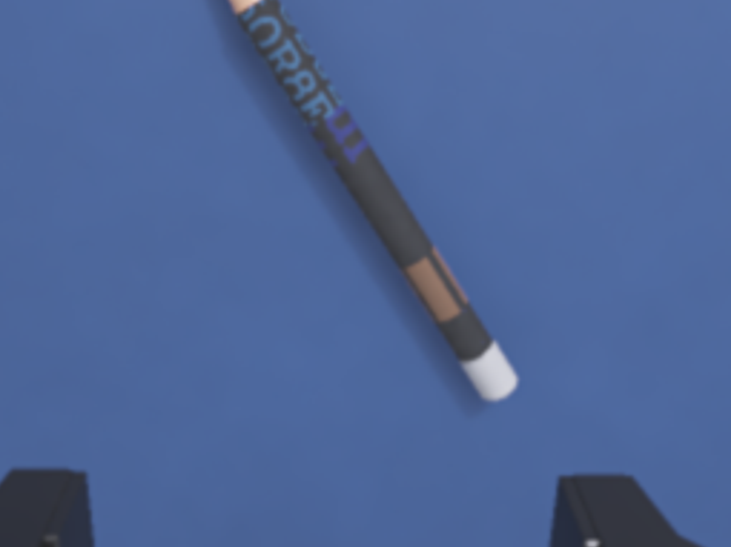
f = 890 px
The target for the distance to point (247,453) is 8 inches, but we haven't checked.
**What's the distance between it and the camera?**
That's 10.5 inches.

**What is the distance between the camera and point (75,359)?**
Approximately 9.9 inches.

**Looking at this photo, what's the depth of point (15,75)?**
About 8.7 inches from the camera.

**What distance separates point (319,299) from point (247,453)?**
Just about 2.2 inches.

